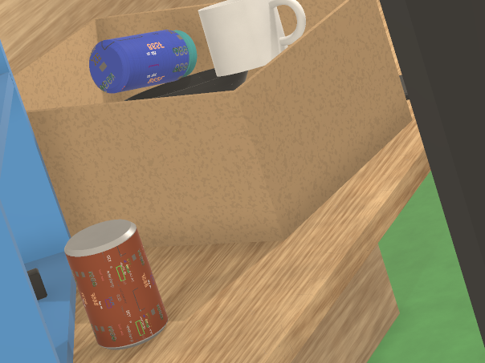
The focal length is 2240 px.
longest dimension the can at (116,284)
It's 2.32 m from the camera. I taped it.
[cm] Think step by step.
Distance ≈ 232.0 cm, as given
Edge pixels: (95, 224), (137, 344)
Size in pixels = √((137 - 95)² + (344 - 224)²) = 127 px
True size = distance · size in pixels / focal length = 232.0 · 127 / 2240 = 13.2 cm
